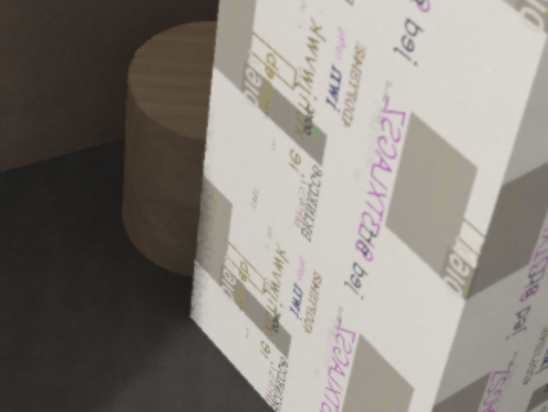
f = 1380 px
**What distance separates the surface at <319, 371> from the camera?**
0.258 metres

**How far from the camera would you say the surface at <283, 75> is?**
0.228 metres

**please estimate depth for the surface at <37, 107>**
0.312 metres

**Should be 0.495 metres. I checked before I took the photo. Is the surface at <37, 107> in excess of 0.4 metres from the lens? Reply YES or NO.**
YES

